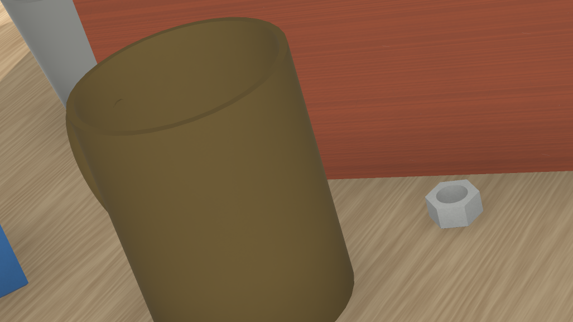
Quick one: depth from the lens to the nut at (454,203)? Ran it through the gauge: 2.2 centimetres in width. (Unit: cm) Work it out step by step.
Physical size ~ 2.2 cm (as stated)
Edge pixels: (427, 207), (481, 201)
Size in the image = sqrt((481 - 427)**2 + (207 - 201)**2) = 54 px
Focal length ~ 1100 px
Distance from the camera = focal length * physical size / size in the image = 1100 * 2.2 / 54 = 44.8 cm
